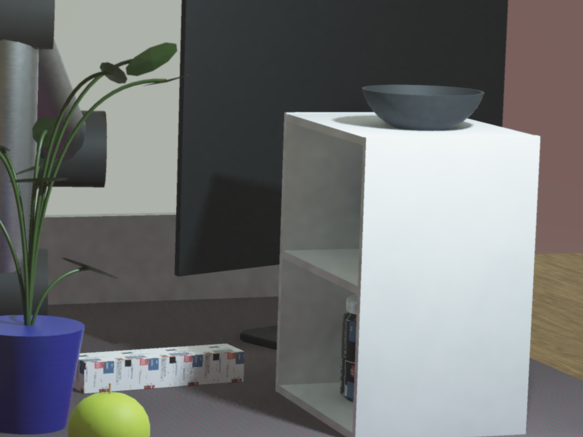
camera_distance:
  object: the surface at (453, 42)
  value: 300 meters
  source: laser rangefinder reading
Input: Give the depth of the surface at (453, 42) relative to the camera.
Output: 300 meters can't be right. It looks like about 2.88 meters.
